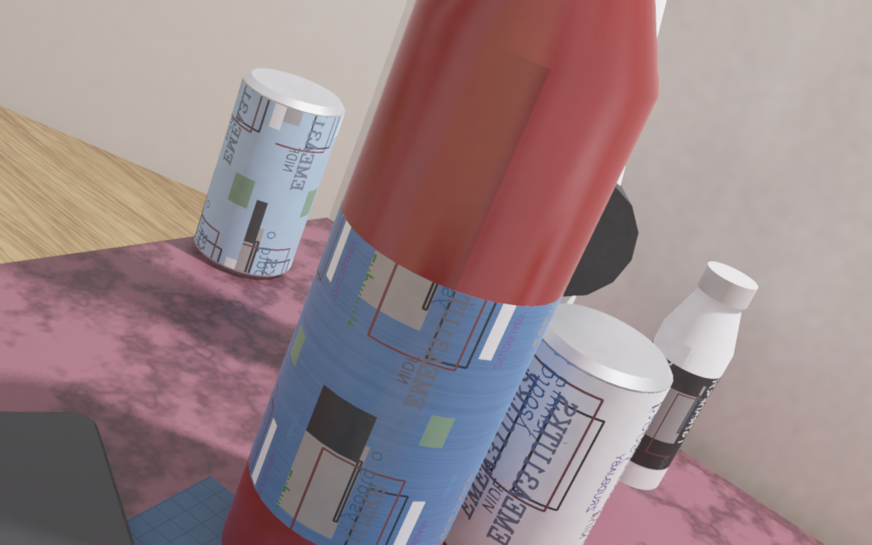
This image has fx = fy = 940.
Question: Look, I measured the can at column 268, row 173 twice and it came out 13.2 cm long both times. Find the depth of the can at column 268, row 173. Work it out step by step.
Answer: Real span = 13.2 cm (given)
Edge pixels: (234, 273), (299, 77)
Span in the image = sqrt((299 - 234)**2 + (273 - 77)**2) = 206 px
Distance = focal length * real span / span in the image = 940 * 13.2 / 206 = 60.2 cm
